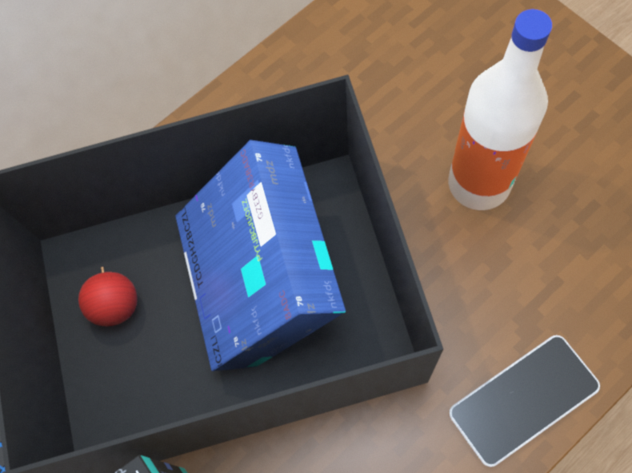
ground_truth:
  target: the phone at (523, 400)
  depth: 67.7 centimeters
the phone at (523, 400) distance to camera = 67.7 centimeters.
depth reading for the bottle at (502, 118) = 60 centimeters.
